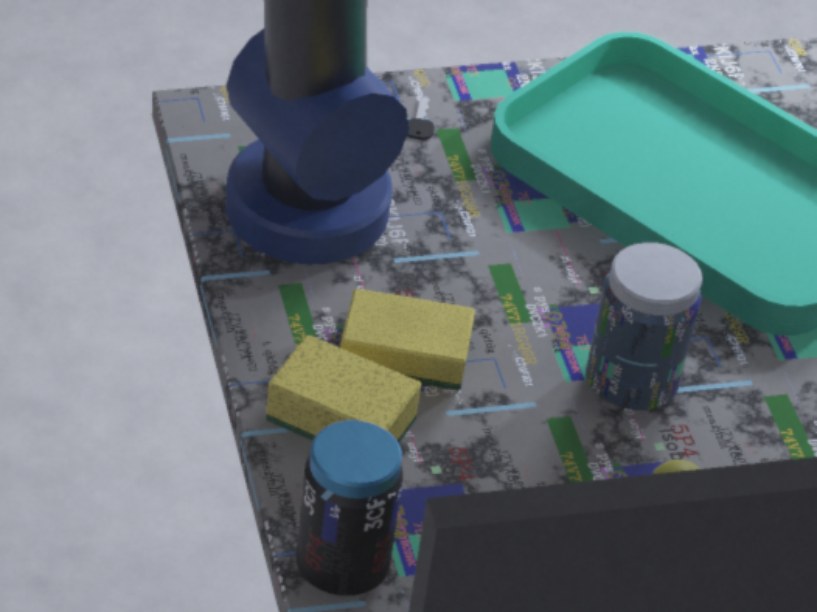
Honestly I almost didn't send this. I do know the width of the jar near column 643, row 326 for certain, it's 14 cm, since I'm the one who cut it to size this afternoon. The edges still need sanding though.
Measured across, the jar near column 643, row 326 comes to 14 cm.
